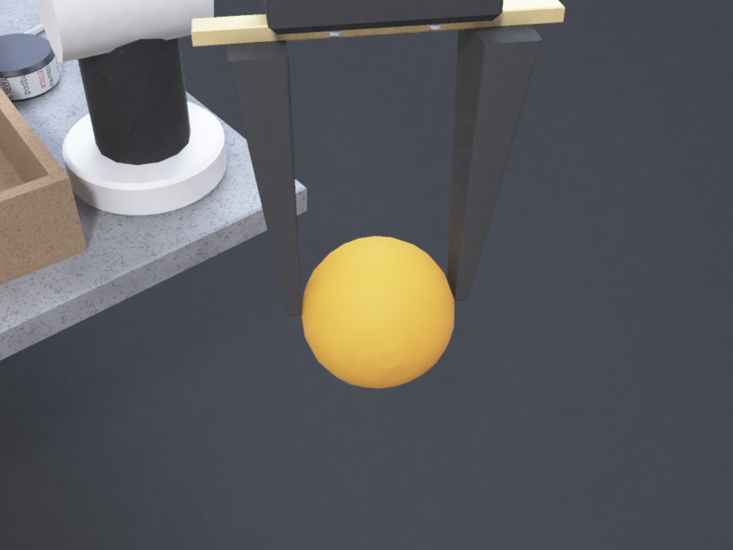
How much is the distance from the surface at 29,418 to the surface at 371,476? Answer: approx. 556 millimetres
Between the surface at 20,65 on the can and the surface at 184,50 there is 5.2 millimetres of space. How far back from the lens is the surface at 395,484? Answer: approx. 1305 millimetres
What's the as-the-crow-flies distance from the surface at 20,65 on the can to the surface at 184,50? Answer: That 5.2 millimetres doesn't fit this picture. I'd estimate 1445 millimetres.
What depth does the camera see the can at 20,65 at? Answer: approx. 839 millimetres
